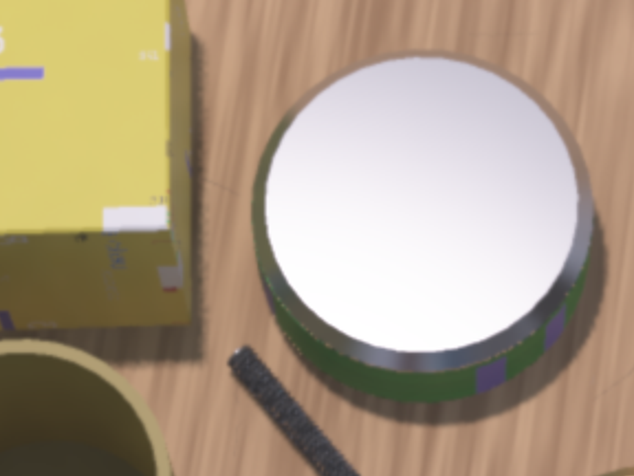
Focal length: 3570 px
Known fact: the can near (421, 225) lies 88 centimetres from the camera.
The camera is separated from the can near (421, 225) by 88 centimetres.
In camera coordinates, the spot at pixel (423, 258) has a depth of 87.7 centimetres.
